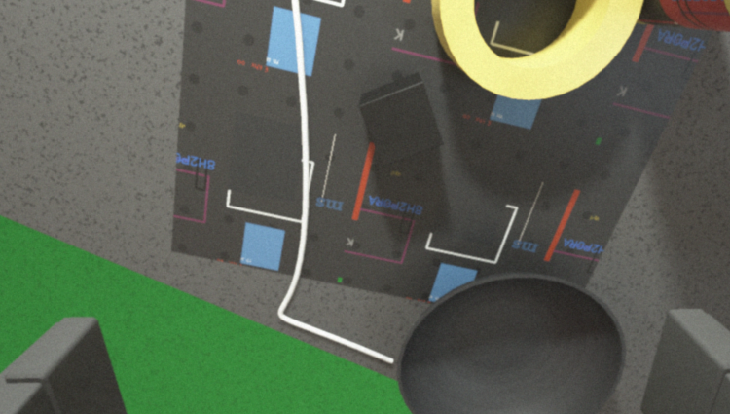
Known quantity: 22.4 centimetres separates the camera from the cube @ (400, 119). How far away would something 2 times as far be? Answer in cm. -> 44.8
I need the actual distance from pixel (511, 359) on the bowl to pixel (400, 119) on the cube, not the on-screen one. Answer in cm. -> 19.7
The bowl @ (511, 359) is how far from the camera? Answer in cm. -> 32
